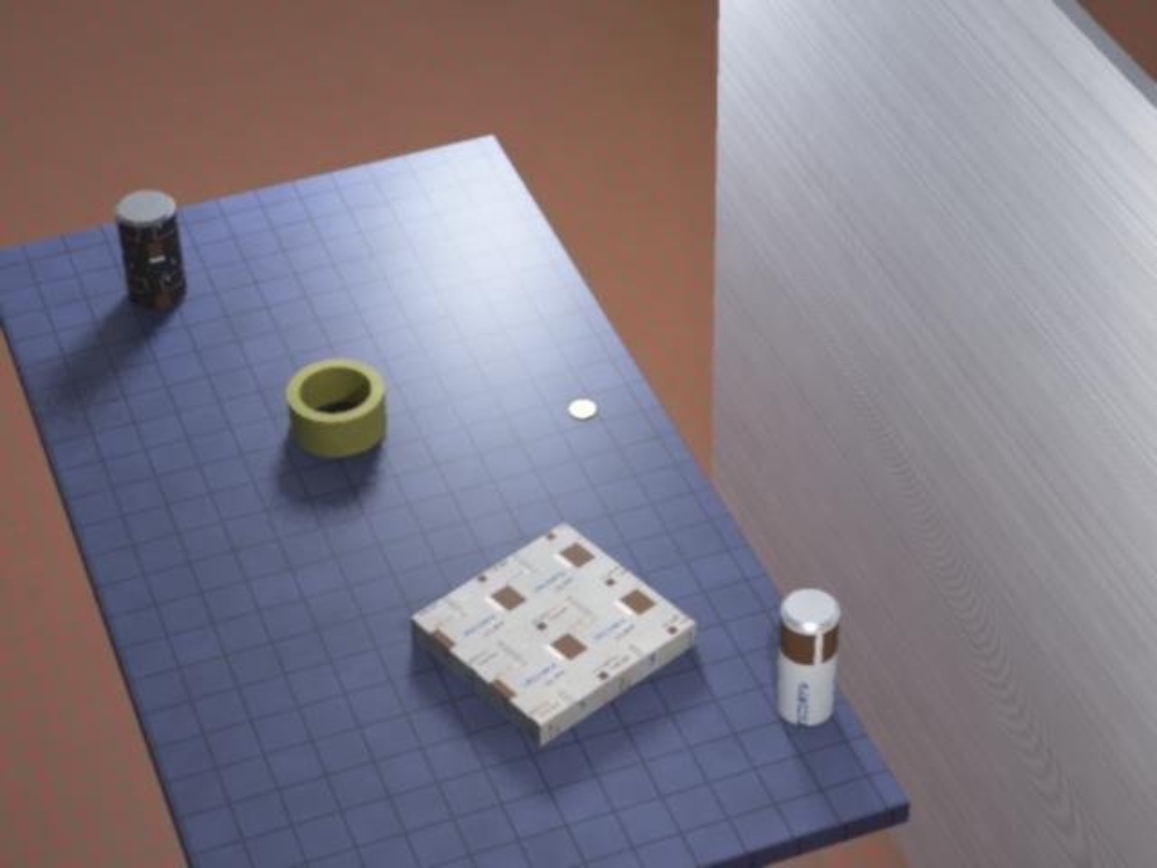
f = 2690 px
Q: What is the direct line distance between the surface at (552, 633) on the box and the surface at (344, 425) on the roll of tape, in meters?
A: 0.36 meters
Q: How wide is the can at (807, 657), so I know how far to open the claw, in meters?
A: 0.05 meters
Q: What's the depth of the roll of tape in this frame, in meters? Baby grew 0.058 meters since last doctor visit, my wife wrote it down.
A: 2.78 meters
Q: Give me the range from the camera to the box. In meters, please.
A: 2.56 meters
